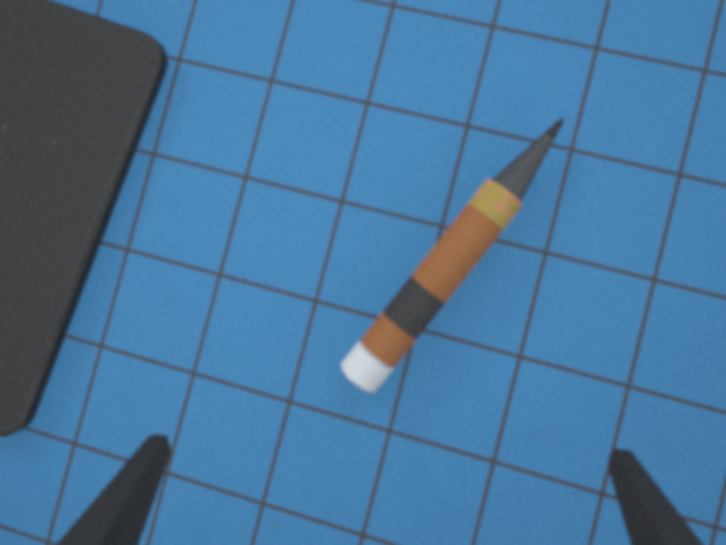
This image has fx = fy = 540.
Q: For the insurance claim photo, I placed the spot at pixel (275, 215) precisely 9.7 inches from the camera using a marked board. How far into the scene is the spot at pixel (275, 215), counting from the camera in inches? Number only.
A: 9.7
